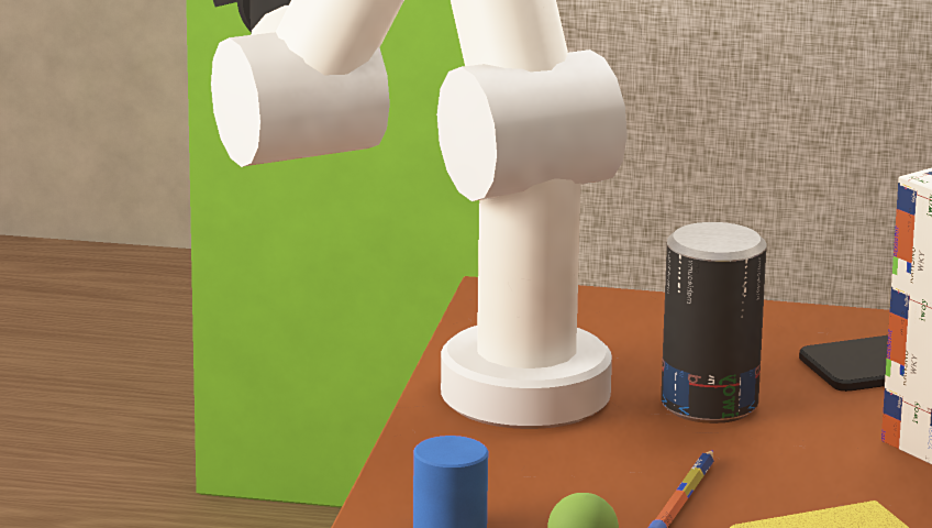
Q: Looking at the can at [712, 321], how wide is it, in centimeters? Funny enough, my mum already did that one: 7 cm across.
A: 7 cm
